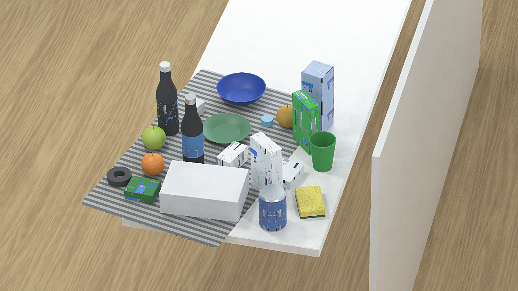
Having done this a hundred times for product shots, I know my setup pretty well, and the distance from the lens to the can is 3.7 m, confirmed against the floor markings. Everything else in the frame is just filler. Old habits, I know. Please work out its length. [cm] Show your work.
Depth = 370.0 cm, as given
Edges: (272, 184), (272, 231)
Span in the image = 231 - 184 = 47 px
Focal length ≈ 1960 px
True span = depth × span in the image / focal length = 370.0 × 47 / 1960 = 8.9 cm
